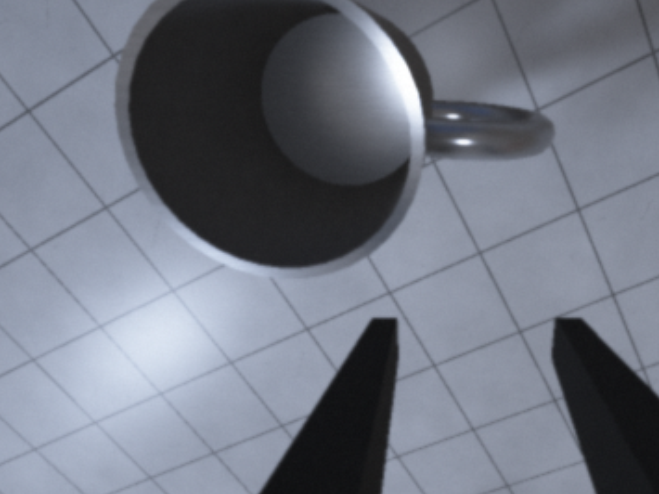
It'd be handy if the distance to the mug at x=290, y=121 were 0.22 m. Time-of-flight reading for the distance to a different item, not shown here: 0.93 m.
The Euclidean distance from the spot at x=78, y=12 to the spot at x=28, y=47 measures 0.03 m.
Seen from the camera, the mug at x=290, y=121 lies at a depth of 0.18 m.
